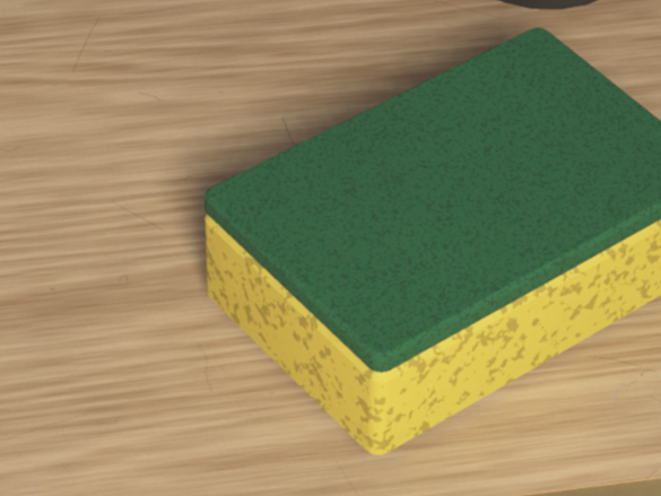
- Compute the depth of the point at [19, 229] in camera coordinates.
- Approximately 0.643 m
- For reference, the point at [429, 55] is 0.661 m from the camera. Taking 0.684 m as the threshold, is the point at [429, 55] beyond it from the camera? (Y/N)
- N
